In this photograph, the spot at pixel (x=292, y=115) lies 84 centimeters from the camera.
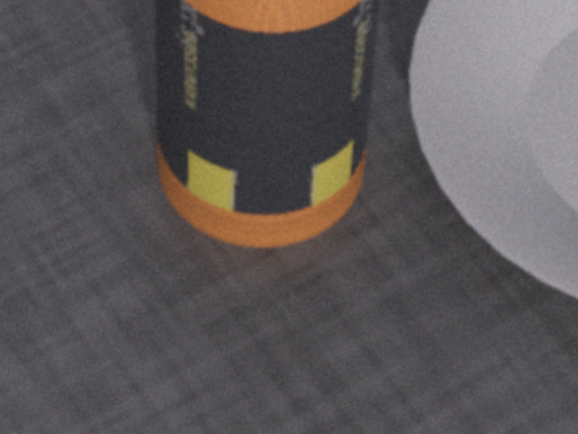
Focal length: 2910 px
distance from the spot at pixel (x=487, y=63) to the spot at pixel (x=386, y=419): 13 centimeters
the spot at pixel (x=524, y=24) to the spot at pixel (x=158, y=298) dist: 15 centimeters
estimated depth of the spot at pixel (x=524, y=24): 93 centimeters
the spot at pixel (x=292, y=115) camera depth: 84 centimeters
